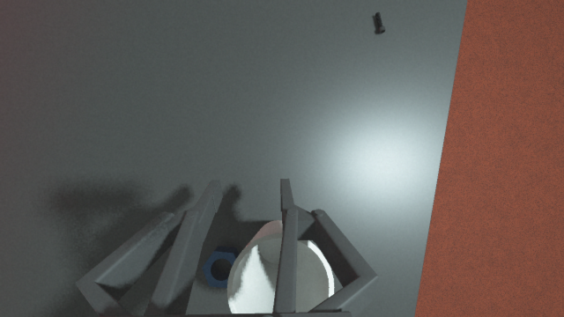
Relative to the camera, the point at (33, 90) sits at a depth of 23.1 cm.
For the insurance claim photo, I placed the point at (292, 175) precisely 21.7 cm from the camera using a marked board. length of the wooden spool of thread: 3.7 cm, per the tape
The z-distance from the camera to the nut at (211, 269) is 19.5 cm.
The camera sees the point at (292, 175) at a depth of 21.7 cm.
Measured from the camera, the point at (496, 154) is 109 cm away.
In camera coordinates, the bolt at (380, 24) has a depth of 22.9 cm.
